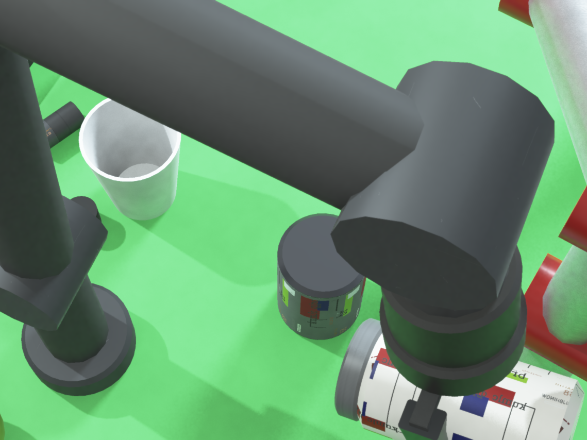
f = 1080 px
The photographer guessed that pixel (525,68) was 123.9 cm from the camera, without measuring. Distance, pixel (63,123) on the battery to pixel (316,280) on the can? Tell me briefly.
Straight line: 31.2 cm.
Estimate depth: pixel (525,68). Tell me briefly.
Roughly 106.9 cm.
